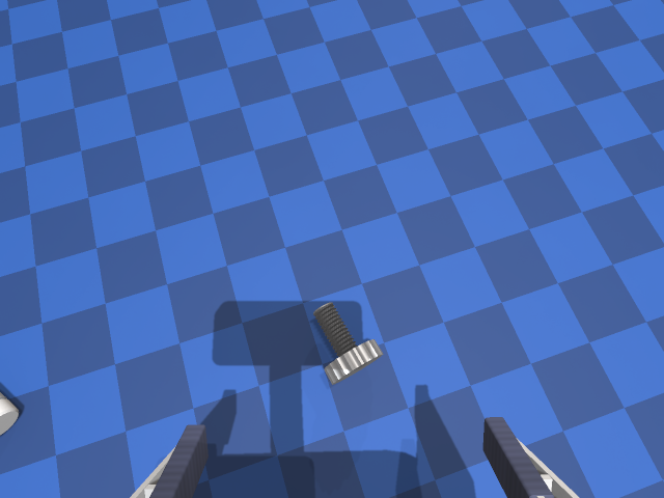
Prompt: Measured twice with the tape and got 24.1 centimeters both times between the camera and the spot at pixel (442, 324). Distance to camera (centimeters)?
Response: The depth at the spot at pixel (442, 324) is 24.1 centimeters.

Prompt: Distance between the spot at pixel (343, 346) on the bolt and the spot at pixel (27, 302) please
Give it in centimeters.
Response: In the real scene, the spot at pixel (343, 346) on the bolt and the spot at pixel (27, 302) are separated by 17.5 centimeters, point to point.

